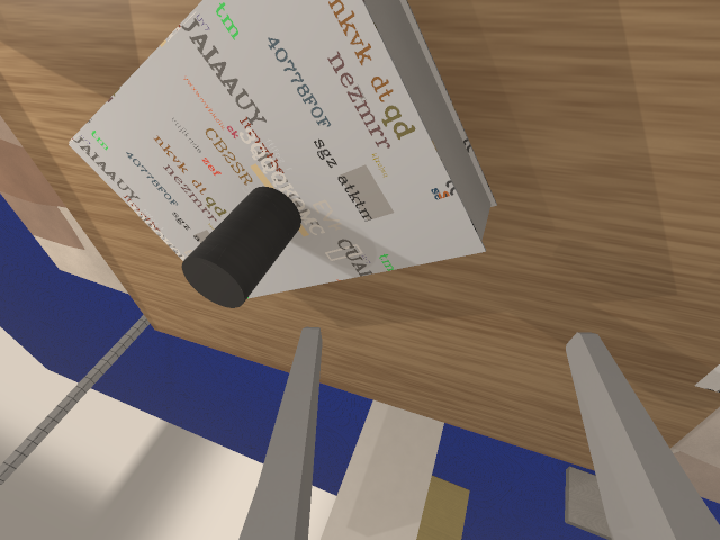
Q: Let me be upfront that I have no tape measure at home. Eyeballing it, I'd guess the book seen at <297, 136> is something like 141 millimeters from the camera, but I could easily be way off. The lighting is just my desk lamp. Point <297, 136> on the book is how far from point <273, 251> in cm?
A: 4.7 cm
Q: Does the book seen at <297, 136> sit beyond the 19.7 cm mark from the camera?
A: No
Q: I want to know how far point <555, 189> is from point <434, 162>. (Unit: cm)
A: 6 cm
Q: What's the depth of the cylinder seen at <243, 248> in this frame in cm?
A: 15.3 cm
